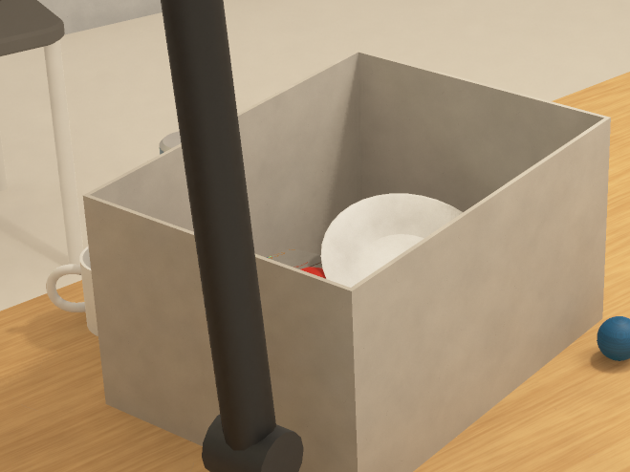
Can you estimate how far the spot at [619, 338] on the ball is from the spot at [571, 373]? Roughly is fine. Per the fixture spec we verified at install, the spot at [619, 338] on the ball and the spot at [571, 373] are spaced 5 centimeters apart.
5 centimeters

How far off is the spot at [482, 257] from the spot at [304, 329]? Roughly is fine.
It comes to 17 centimeters.

